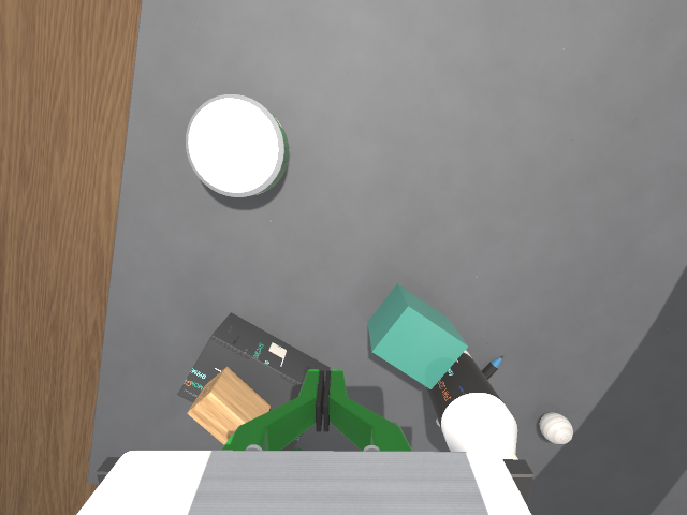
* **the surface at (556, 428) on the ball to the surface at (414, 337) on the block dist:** 21 centimeters
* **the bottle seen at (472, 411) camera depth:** 26 centimeters
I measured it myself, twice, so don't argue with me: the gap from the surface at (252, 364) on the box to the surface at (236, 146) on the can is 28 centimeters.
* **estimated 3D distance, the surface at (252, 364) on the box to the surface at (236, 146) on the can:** 28 centimeters
